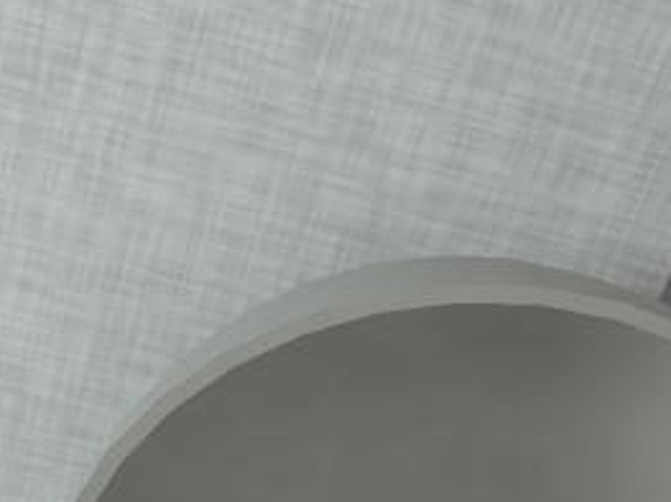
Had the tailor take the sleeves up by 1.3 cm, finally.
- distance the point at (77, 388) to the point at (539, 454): 10 cm
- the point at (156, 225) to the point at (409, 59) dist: 6 cm
